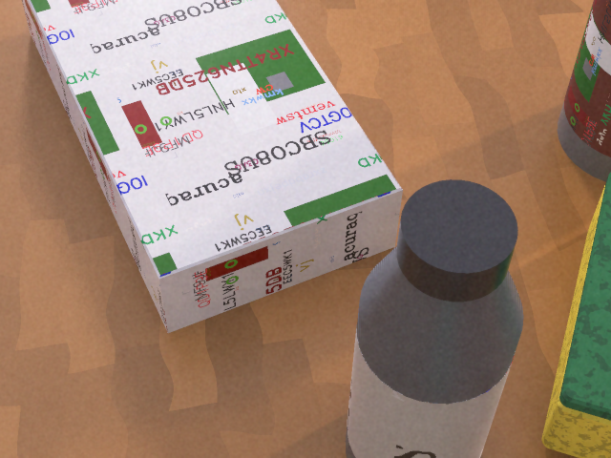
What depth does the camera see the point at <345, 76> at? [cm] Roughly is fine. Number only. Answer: 49
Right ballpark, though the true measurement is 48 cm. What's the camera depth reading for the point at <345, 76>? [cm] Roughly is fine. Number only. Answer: 48
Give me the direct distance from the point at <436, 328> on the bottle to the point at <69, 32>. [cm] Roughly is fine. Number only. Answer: 23
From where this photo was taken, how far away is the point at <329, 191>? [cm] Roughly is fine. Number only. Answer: 39
